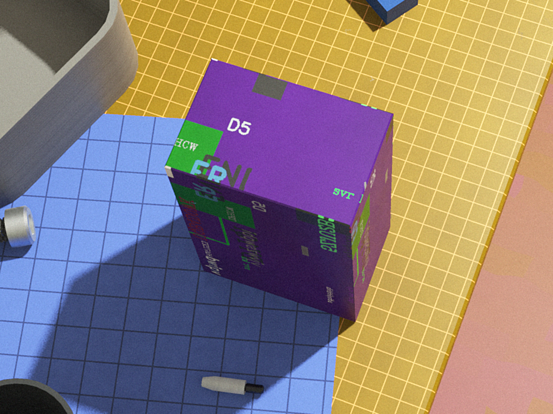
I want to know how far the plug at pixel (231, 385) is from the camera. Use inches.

About 30.4 inches.

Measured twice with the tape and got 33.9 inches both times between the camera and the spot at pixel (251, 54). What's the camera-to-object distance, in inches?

33.9 inches.

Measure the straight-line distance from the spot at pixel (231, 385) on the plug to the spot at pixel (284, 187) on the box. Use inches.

About 6.8 inches.

